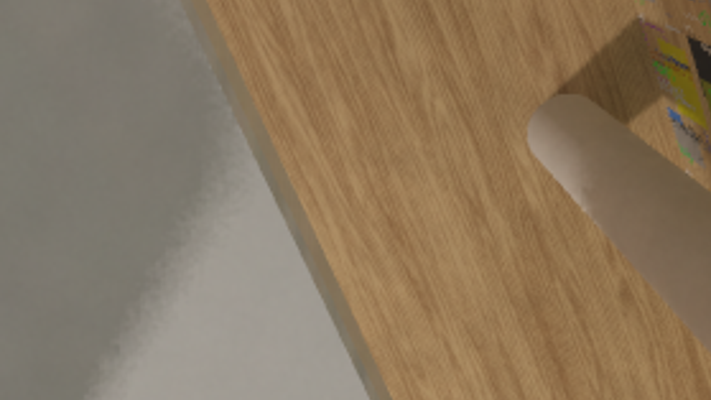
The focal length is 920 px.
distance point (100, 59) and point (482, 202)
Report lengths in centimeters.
around 98.2 centimetres
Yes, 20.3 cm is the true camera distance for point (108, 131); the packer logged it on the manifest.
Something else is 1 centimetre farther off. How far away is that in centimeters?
21.3 centimetres
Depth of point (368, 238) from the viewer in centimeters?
around 115.9 centimetres
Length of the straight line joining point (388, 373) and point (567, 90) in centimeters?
around 42.7 centimetres
